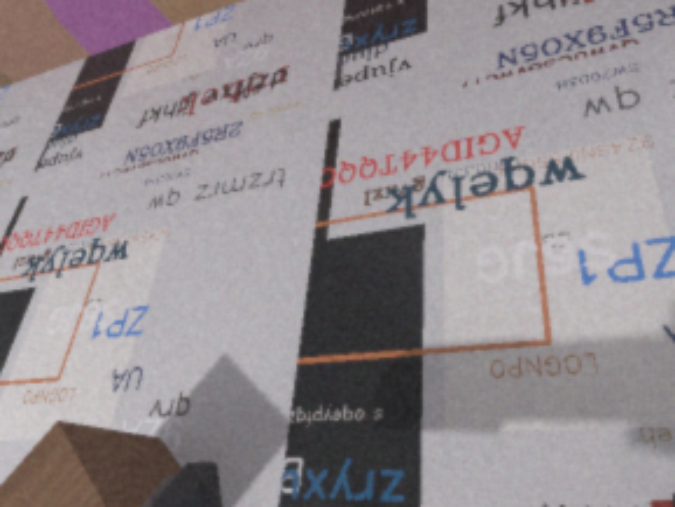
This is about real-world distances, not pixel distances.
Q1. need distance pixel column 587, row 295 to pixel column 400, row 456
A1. Somewhere around 0.072 m.

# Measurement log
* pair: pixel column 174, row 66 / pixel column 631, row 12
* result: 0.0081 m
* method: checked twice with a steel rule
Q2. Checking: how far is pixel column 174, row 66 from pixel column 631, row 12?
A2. It looks closer to 0.243 m, so I'd double-check that 0.0081 m.

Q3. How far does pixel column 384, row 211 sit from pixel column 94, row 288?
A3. About 0.141 m.

